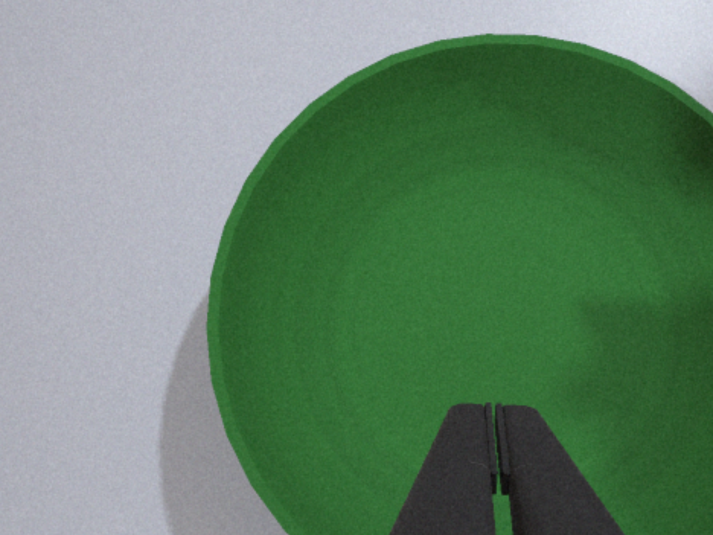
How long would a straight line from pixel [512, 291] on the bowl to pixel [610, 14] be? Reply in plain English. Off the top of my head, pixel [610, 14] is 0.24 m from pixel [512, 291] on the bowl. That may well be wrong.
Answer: The Euclidean distance from pixel [512, 291] on the bowl to pixel [610, 14] measures 0.1 m.
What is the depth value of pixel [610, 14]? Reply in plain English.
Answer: The distance from the camera to pixel [610, 14] is 0.24 m.
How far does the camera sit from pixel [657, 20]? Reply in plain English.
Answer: The distance from the camera to pixel [657, 20] is 0.23 m.
